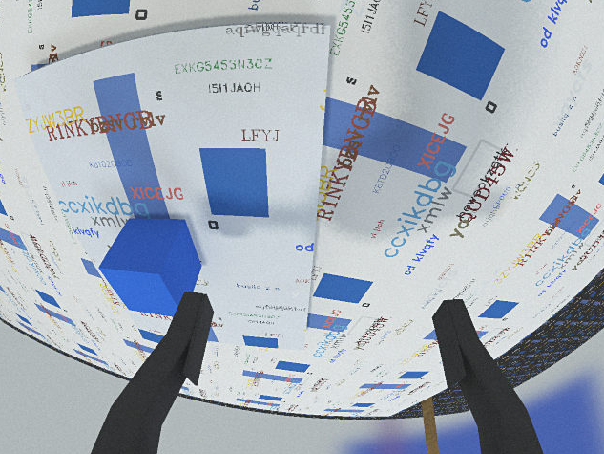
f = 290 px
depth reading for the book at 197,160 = 11.4 cm
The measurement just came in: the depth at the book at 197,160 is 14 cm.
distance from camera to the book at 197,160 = 14 cm
